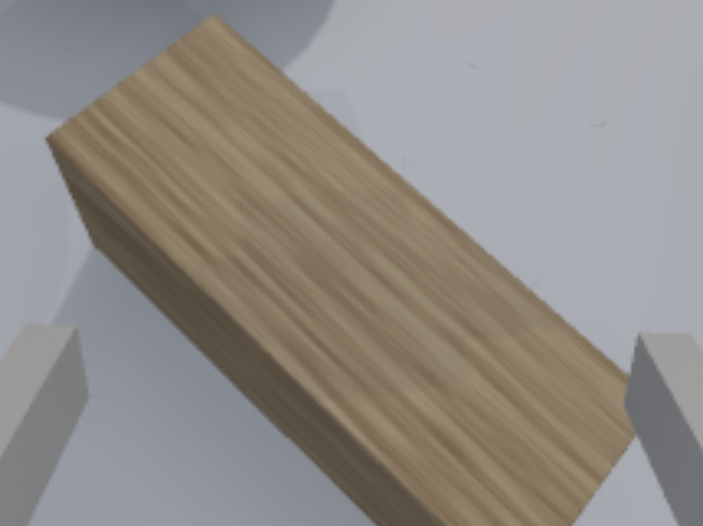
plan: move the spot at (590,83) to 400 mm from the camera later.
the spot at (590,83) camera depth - 246 mm
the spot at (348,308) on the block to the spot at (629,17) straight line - 170 mm
